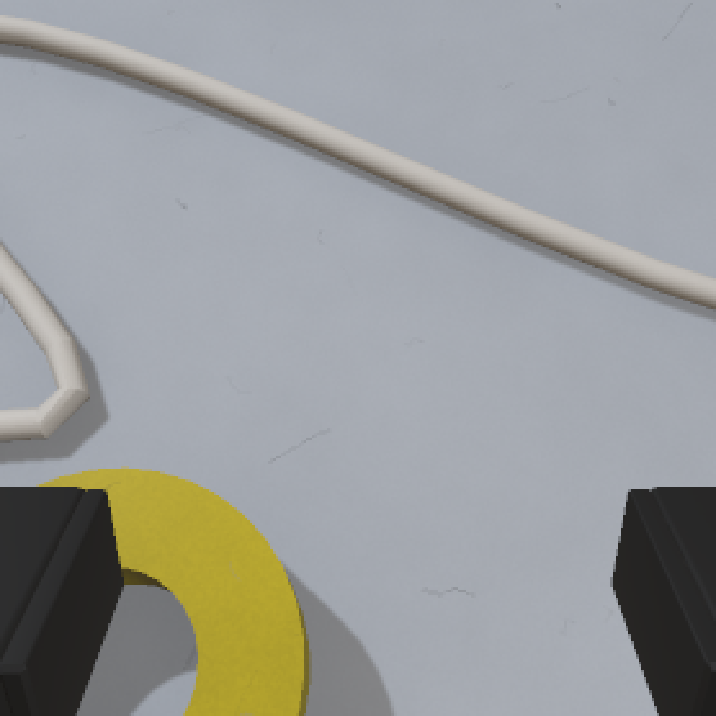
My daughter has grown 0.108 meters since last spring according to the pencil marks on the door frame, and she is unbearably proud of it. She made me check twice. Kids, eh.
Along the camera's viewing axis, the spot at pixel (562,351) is 0.177 meters out.
